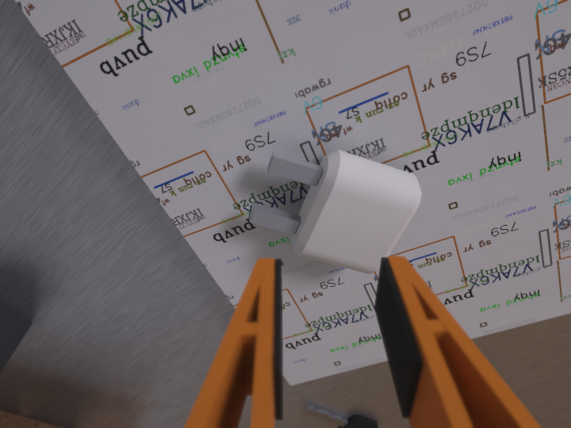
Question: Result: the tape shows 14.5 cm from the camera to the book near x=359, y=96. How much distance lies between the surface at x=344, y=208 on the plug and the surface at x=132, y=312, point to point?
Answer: Approximately 13.6 cm

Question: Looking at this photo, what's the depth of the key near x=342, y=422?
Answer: Approximately 27.4 cm

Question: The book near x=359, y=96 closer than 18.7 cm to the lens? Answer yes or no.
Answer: Yes

